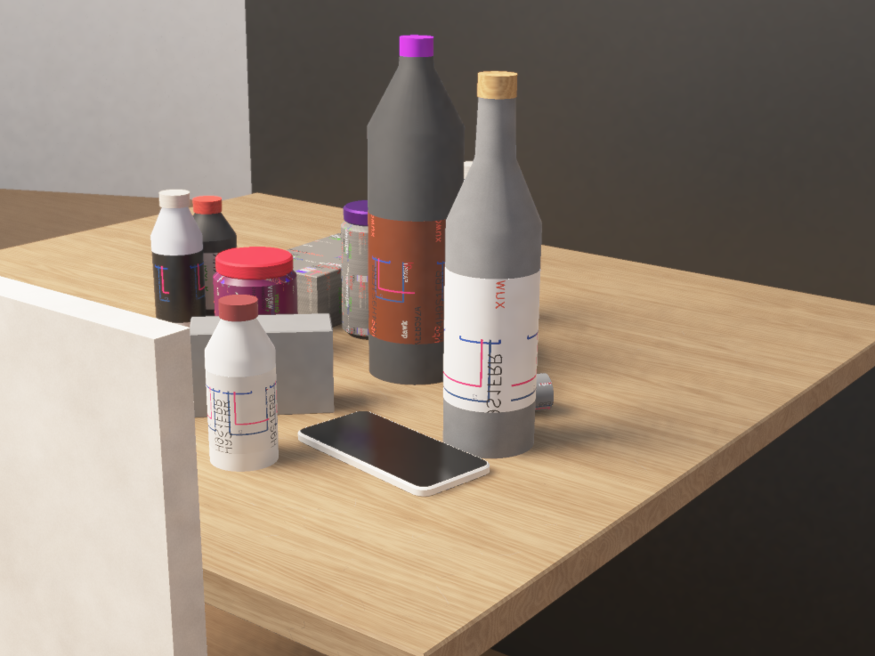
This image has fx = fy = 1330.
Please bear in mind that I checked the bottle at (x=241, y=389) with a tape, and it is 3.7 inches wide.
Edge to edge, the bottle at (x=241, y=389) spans 3.7 inches.
